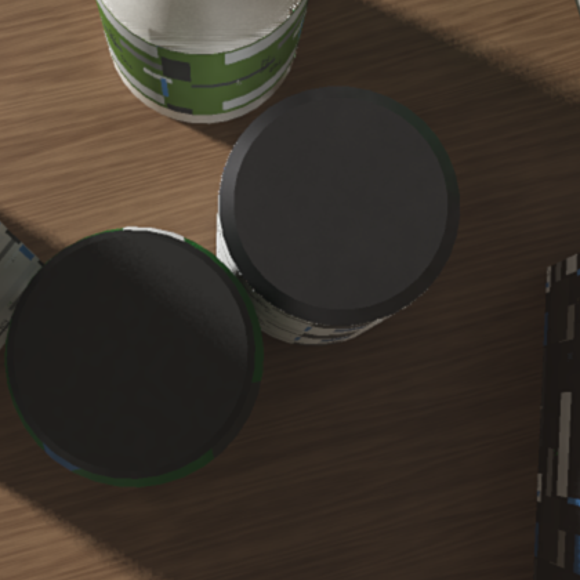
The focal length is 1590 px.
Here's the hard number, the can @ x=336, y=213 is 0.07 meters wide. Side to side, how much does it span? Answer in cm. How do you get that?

Physical span = 7.0 cm, as given
There's nothing to calculate: the width is 7.0 cm.
